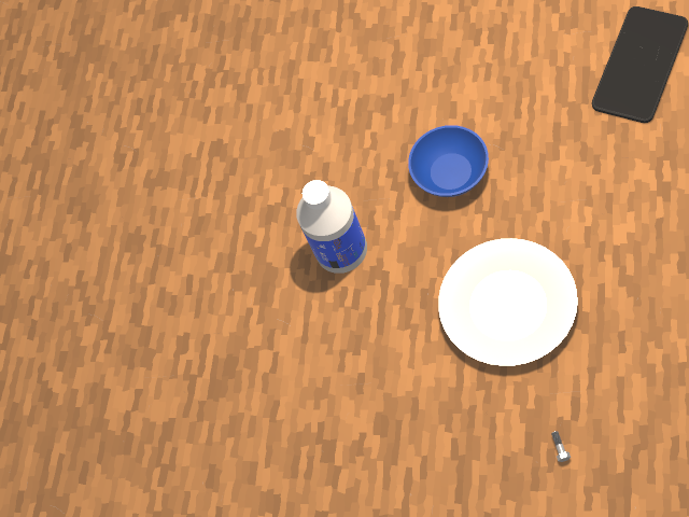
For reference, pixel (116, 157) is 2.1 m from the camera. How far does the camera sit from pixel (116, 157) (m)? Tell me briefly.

The camera sees pixel (116, 157) at a depth of 2.1 m.

